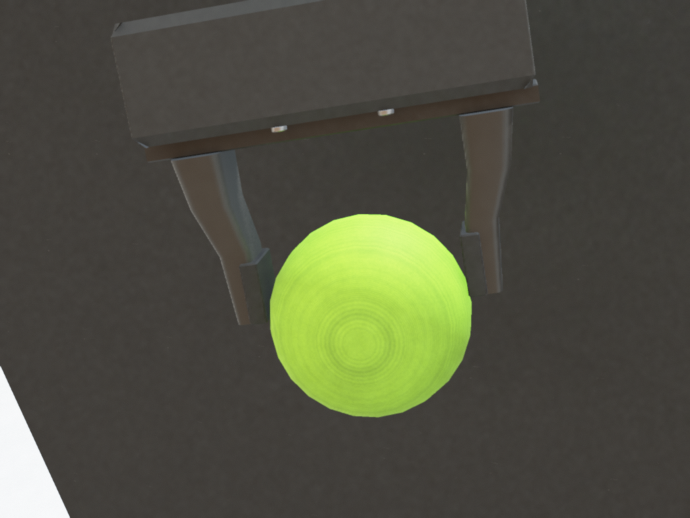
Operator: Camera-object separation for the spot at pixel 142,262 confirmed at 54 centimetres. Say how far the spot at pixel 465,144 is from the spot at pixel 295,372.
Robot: About 7.8 centimetres.
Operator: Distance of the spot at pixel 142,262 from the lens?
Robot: 54 centimetres.
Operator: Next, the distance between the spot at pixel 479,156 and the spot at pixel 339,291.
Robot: About 5.2 centimetres.
